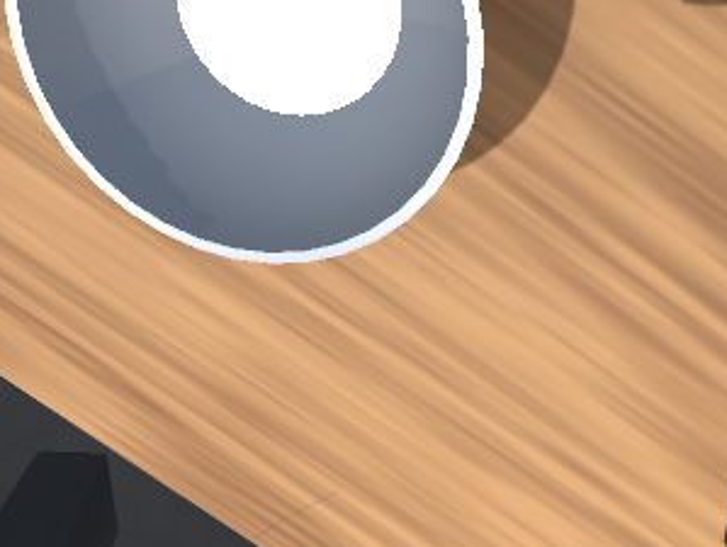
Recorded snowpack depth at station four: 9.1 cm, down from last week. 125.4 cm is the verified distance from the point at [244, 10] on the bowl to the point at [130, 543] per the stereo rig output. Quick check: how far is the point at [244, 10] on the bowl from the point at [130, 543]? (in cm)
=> 125.4
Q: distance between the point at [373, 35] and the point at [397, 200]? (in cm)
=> 3.5
